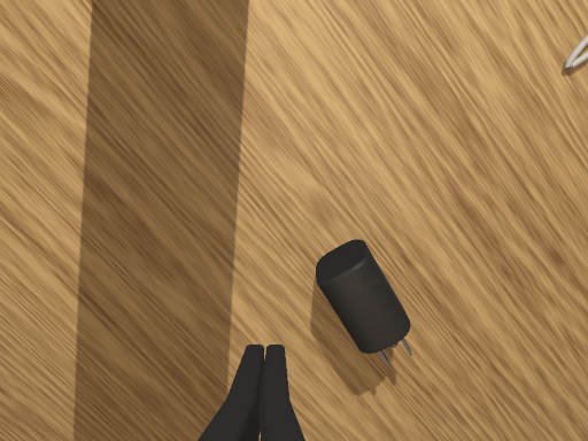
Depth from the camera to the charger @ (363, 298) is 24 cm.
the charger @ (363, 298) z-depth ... 24 cm.
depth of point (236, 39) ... 25.4 cm.
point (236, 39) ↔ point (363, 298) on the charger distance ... 18.7 cm.
